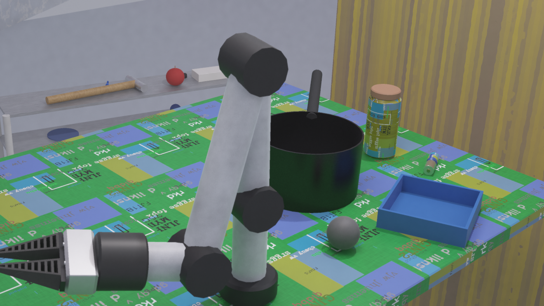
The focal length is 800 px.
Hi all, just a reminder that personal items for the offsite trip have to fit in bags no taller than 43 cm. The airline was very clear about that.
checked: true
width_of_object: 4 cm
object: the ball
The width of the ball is 4 cm.
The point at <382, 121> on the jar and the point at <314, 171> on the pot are 21 cm apart.
